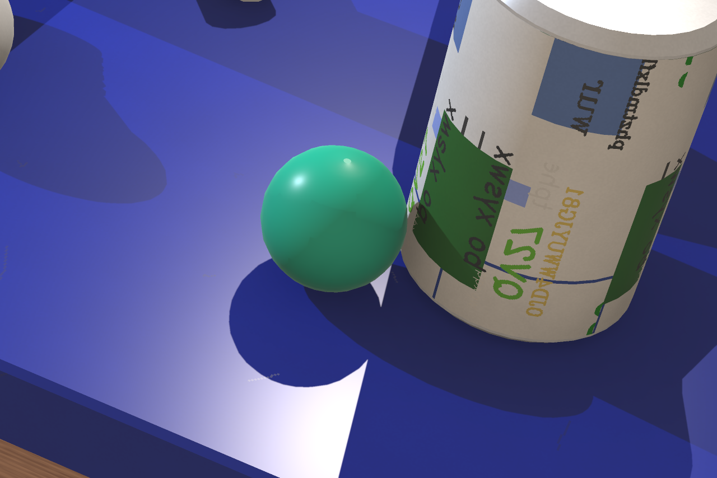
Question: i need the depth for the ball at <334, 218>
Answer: approx. 496 mm

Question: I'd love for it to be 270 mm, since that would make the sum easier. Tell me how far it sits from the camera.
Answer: approx. 496 mm

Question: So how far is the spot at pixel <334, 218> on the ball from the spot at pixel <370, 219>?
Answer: approx. 11 mm

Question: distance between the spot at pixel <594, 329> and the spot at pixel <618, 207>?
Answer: approx. 50 mm

